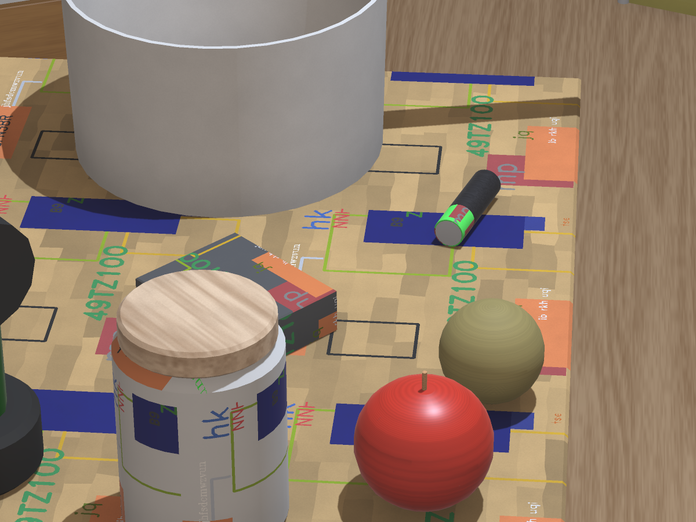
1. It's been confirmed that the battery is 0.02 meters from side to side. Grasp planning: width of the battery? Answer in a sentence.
The true width of the battery is 0.02 meters.
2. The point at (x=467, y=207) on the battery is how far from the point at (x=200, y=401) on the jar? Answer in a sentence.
As the crow flies, the point at (x=200, y=401) on the jar to the point at (x=467, y=207) on the battery is 0.41 meters.
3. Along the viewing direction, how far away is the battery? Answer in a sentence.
The battery is at a depth of 1.8 meters.
